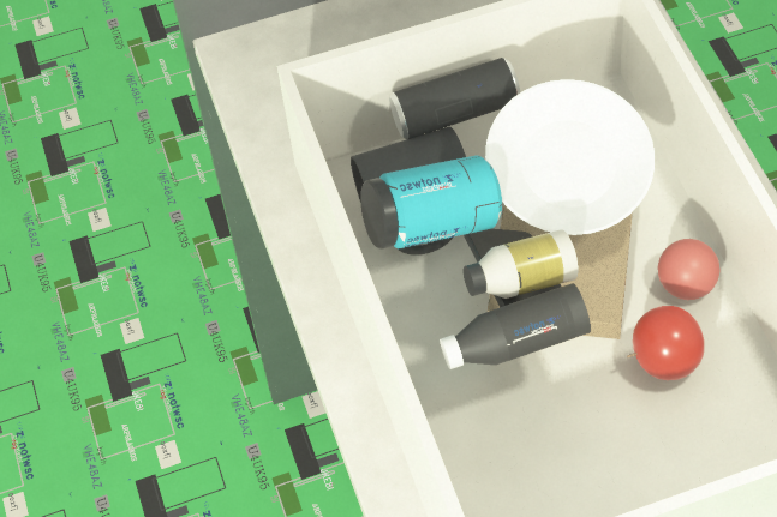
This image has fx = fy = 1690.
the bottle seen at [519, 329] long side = 0.14 metres.
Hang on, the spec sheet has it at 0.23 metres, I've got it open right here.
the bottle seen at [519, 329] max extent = 0.23 metres.
